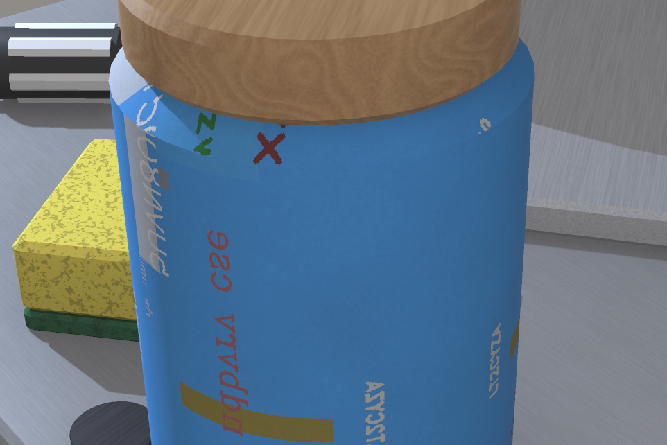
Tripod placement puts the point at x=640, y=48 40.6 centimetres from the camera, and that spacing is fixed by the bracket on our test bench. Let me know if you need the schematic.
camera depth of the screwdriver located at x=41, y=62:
39.2 centimetres.
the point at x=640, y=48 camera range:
40.6 centimetres.
